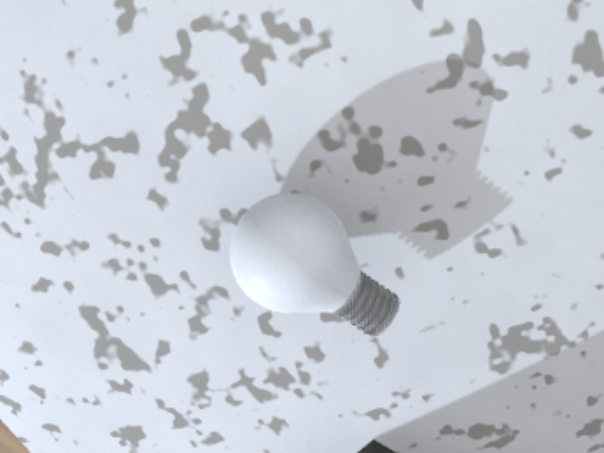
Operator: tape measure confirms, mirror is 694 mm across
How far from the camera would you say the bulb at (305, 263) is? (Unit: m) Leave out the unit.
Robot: 0.165
